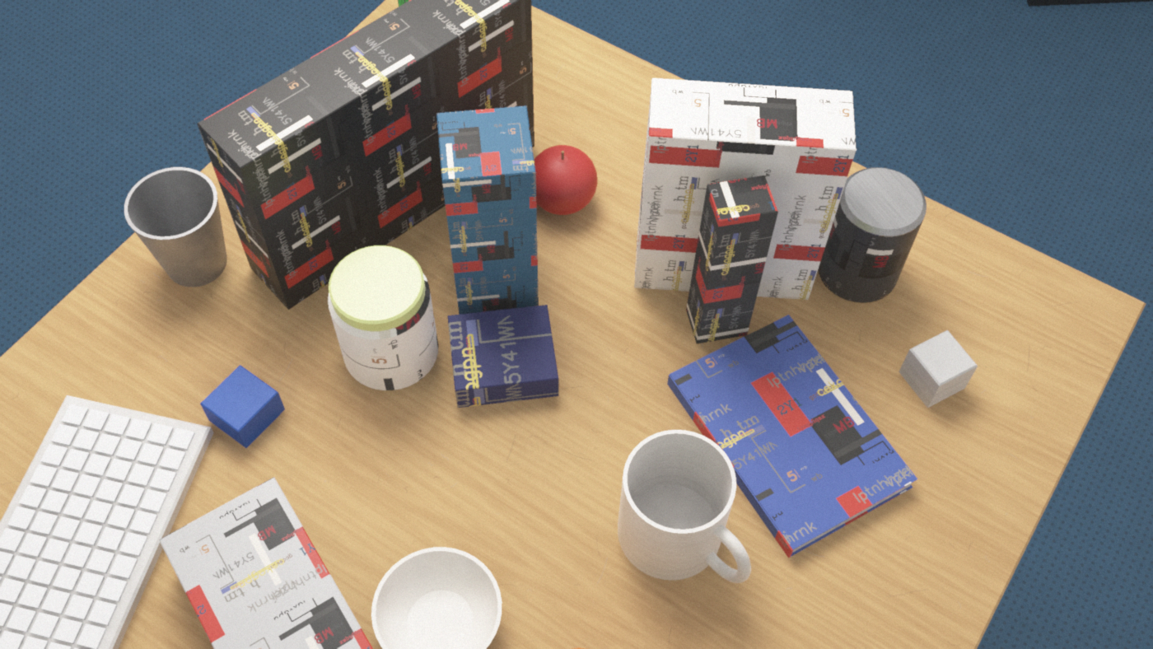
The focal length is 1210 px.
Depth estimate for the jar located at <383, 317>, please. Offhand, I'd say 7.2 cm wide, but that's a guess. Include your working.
Physical size ≈ 8.0 cm
Edge pixels: (334, 326), (432, 309)
Size in pixels = √((432 - 334)² + (326 - 309)²) = 99 px
Distance = focal length · physical size / size in pixels = 1210 · 8.0 / 99 = 97.8 cm
